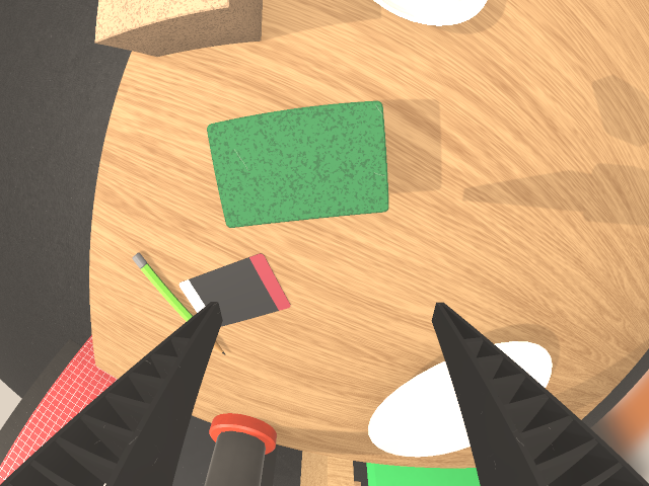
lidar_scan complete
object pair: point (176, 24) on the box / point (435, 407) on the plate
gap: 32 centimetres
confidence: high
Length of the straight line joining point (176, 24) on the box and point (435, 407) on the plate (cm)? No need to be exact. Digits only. 32
